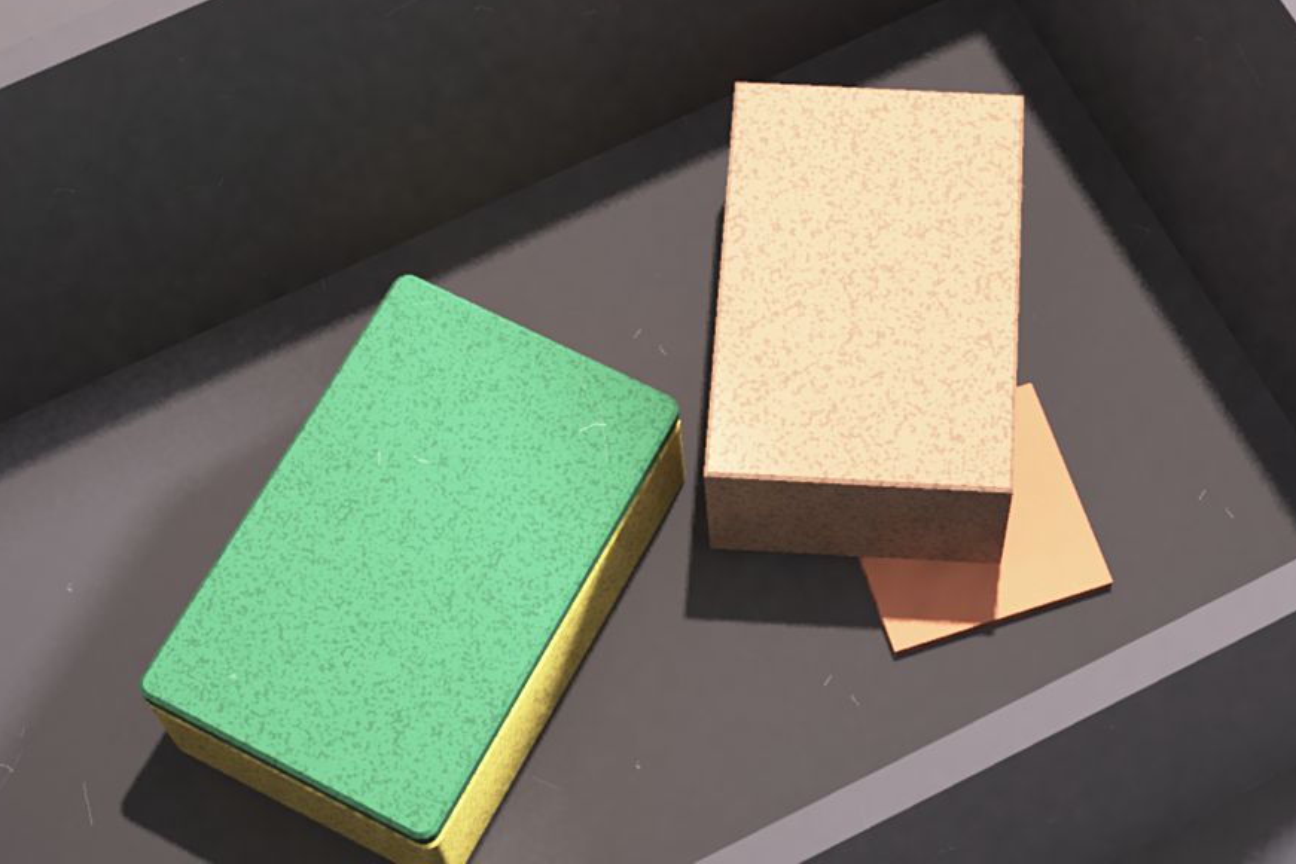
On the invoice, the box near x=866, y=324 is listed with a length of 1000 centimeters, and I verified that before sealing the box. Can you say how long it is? About 9.7 centimeters, going by the photo. Is 1000 centimeters a typo?
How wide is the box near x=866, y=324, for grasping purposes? 6 centimeters
